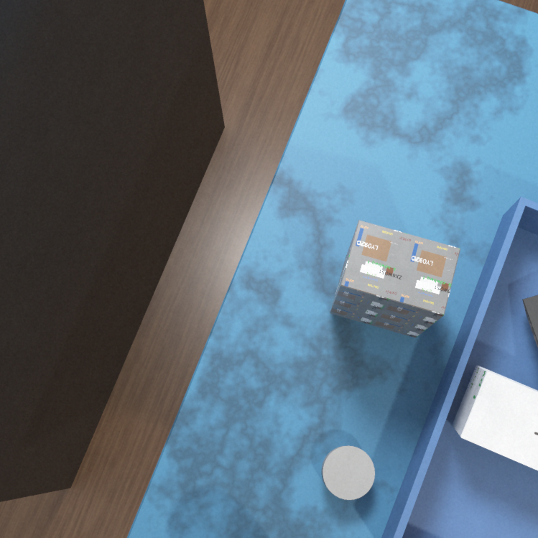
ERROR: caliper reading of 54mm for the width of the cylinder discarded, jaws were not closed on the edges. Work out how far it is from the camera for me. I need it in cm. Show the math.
True span ≈ 5.3 cm
Edge pixels: (322, 472), (374, 472)
Span in pixels = 374 - 322 = 52 px
Focal length ≈ 870 px
Distance = focal length * true span / span in pixels = 870 * 5.3 / 52 = 88.7 cm
